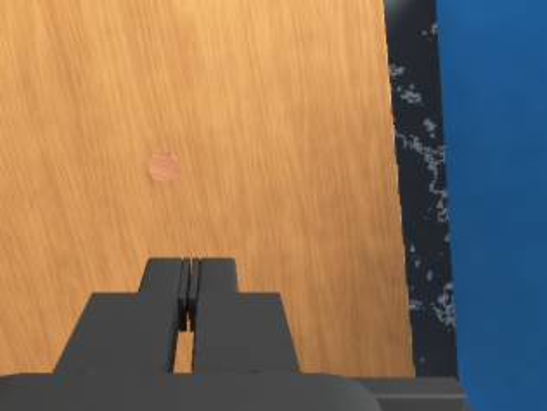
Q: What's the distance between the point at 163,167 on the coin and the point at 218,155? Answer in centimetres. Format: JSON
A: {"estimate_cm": 4.6}
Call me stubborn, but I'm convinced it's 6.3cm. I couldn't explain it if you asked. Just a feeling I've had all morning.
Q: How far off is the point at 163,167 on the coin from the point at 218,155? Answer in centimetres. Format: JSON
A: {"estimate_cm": 4.6}
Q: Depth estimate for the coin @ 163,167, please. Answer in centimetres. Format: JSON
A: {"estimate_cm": 36.8}
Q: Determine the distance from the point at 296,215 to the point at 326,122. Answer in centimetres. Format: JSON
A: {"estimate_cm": 8}
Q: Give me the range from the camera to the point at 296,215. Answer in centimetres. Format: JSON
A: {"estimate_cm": 39.5}
